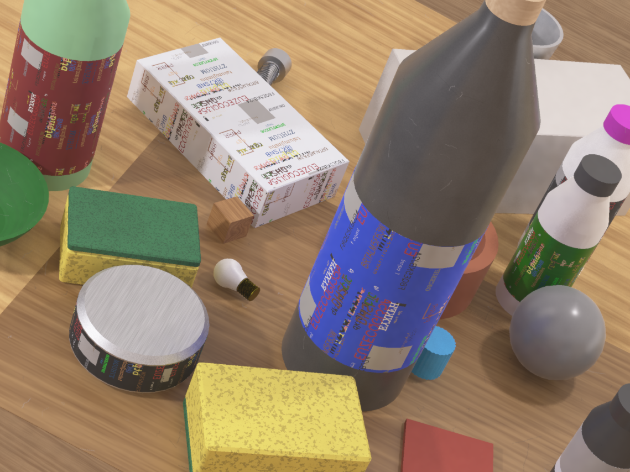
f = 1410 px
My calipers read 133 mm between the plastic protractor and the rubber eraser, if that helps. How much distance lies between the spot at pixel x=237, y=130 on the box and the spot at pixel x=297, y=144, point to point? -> 47 mm
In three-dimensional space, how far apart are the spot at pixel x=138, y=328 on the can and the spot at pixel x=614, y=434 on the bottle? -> 301 mm
